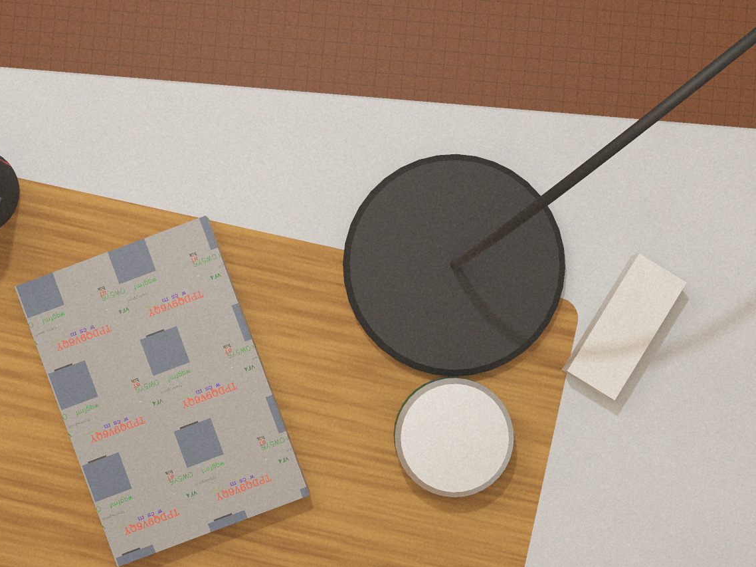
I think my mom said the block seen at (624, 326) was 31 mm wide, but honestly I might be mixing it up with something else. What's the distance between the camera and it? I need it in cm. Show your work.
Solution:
Physical size: about 4.3 cm
Endpoints: (597, 310), (650, 342)
Apparent size = sqrt((650 - 597)^2 + (342 - 310)^2) = 62 px
Focal length: about 1610 px
Distance from the camera = focal length * physical size / apparent size = 1610 * 4.3 / 62 = 111.7 cm
